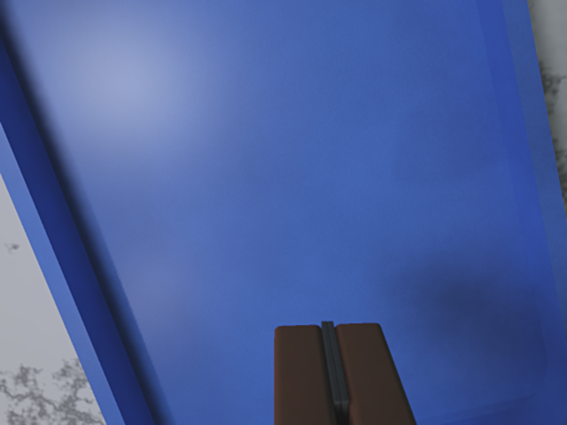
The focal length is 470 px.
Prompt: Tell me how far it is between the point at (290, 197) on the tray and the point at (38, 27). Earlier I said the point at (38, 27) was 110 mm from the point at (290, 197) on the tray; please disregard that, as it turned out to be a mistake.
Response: 120 mm.

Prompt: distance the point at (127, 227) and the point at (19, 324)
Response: 73 mm.

